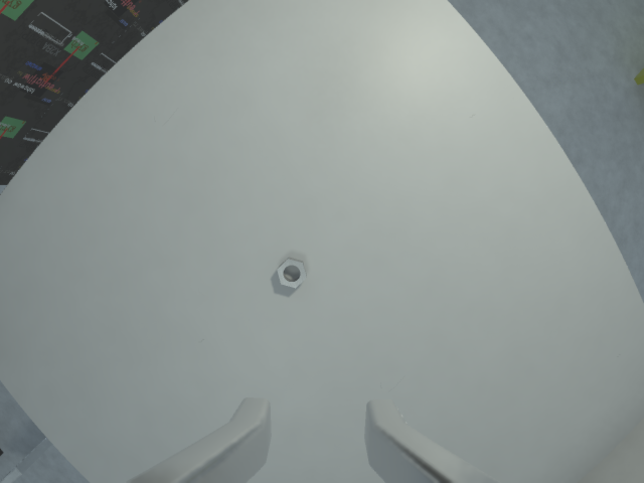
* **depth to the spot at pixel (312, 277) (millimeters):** 406
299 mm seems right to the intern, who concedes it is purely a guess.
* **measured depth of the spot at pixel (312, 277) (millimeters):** 406
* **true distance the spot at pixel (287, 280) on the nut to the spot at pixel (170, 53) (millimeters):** 266
